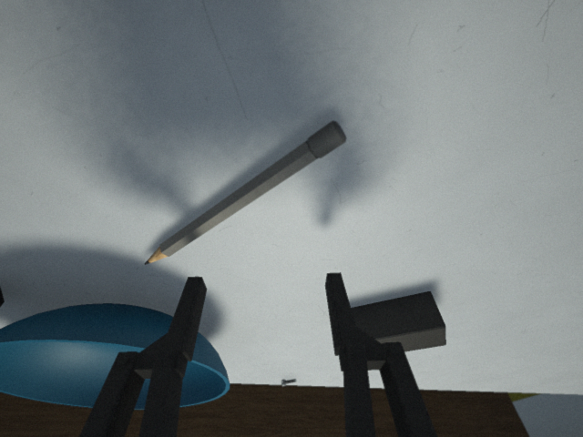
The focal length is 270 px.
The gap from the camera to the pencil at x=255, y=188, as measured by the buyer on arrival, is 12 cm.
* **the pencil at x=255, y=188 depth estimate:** 12 cm.
